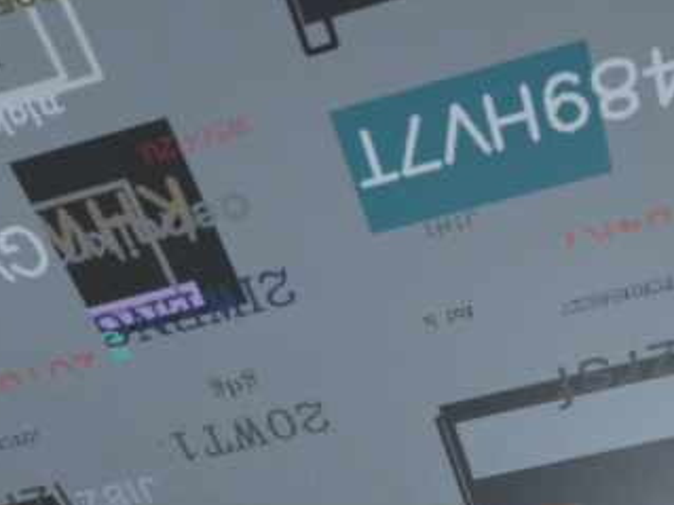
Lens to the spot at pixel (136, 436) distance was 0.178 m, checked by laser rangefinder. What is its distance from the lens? 0.178 m from the camera.
